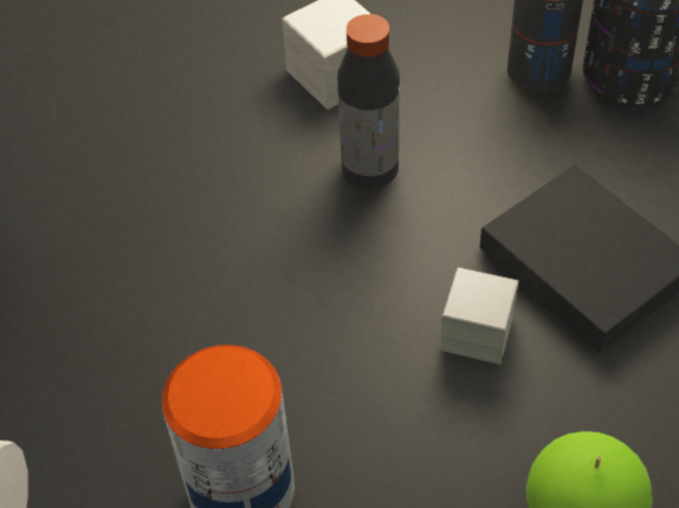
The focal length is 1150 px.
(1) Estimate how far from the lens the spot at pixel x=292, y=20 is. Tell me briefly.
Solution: Depth: 36.3 inches.
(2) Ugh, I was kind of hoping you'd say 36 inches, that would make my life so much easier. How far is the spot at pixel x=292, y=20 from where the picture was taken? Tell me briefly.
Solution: Approximately 36.3 inches.
